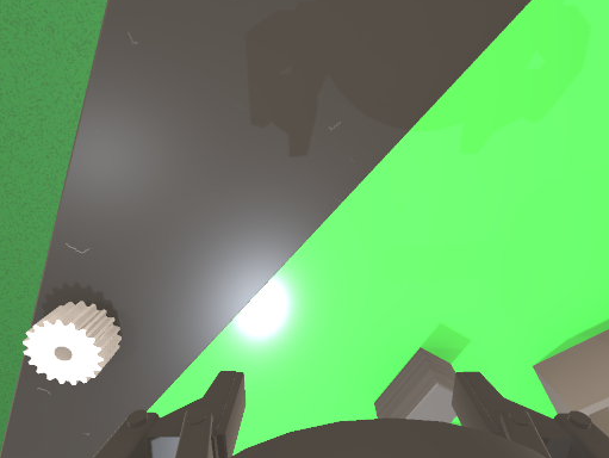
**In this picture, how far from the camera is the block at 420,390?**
Approximately 0.196 m

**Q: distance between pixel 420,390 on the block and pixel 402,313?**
Approximately 0.044 m

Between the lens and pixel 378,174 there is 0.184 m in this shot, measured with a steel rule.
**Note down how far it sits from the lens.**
0.184 m

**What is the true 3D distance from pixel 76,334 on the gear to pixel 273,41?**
Approximately 0.184 m

